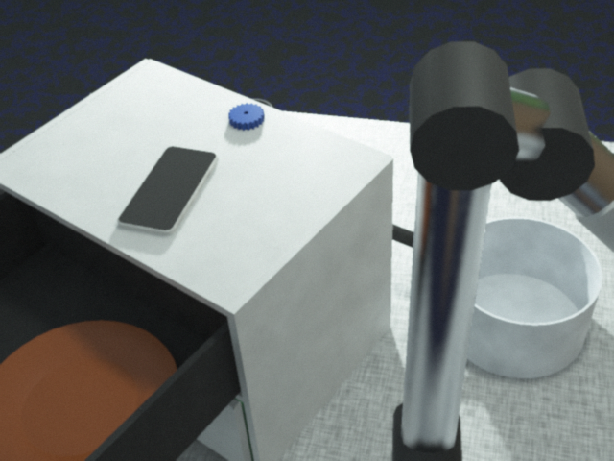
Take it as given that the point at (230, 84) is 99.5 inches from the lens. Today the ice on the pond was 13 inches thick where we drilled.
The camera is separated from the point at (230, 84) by 99.5 inches.
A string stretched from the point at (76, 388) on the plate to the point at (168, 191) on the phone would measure 8.3 inches.
